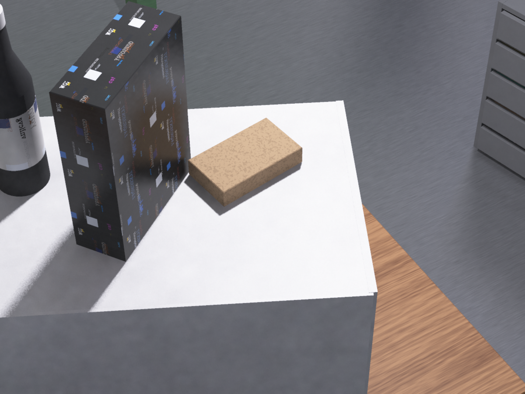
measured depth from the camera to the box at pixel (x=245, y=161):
1.29 m
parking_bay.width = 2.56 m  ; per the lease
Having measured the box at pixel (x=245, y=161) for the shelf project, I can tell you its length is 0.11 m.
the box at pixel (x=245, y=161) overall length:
0.11 m
